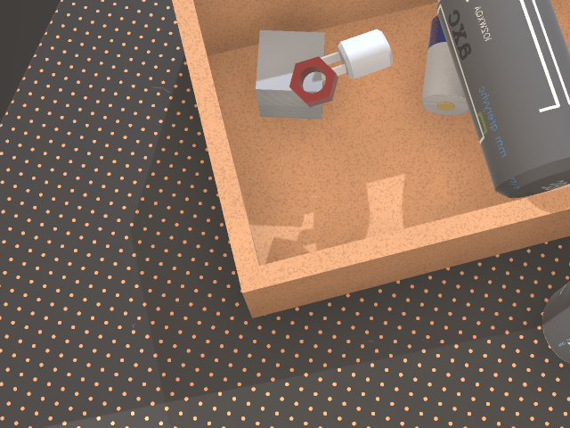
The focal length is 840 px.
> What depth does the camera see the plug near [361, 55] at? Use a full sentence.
The distance between the lens and the plug near [361, 55] is 20.3 in.
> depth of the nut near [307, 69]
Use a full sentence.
Along the camera's viewing axis, the nut near [307, 69] is 20.3 in out.
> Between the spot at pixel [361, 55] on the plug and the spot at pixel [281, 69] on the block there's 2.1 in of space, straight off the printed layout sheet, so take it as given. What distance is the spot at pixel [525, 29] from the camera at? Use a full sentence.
Seen from the camera, the spot at pixel [525, 29] lies at a depth of 19 in.
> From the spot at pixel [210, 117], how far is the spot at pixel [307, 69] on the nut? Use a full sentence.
A string stretched from the spot at pixel [307, 69] on the nut to the spot at pixel [210, 117] would measure 2.7 in.
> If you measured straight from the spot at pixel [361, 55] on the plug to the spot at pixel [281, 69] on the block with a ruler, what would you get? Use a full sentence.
The 3D distance between the spot at pixel [361, 55] on the plug and the spot at pixel [281, 69] on the block comes to 2.1 in.
